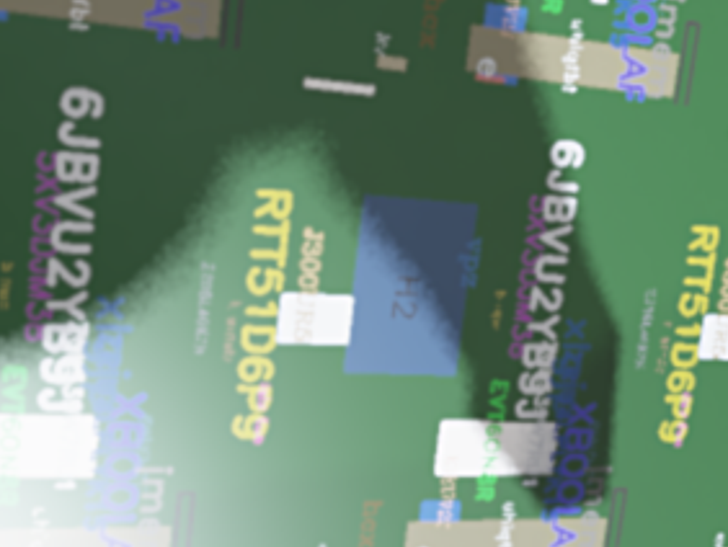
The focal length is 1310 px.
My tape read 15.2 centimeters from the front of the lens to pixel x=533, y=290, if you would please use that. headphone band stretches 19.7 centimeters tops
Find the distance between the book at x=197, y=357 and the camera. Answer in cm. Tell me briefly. 13.6 centimeters from the camera.
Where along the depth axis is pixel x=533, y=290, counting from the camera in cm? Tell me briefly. 15.2 centimeters from the camera.
